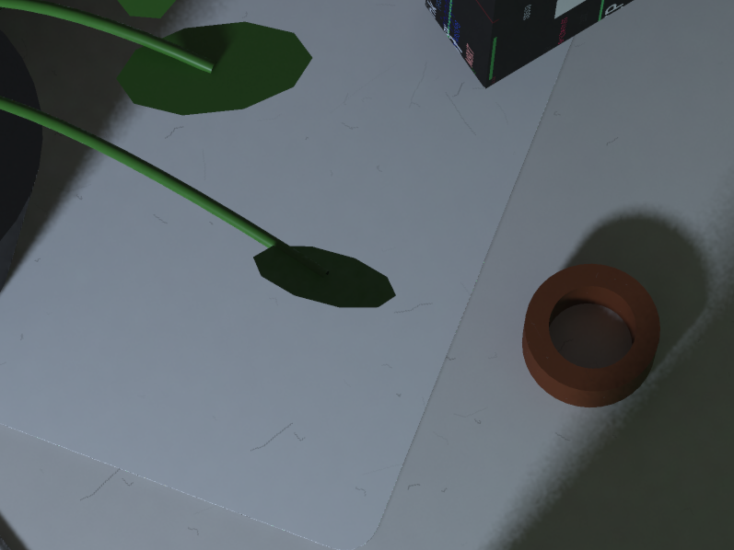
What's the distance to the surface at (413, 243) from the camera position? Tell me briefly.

Roughly 1.45 m from the viewpoint.

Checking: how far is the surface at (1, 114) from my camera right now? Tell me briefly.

Around 1.35 m.

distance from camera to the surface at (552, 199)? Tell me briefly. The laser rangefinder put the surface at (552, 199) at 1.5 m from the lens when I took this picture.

It's 1.5 m away.

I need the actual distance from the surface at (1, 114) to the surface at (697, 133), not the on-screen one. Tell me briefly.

0.29 m

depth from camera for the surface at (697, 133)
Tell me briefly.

The depth is 1.51 m.

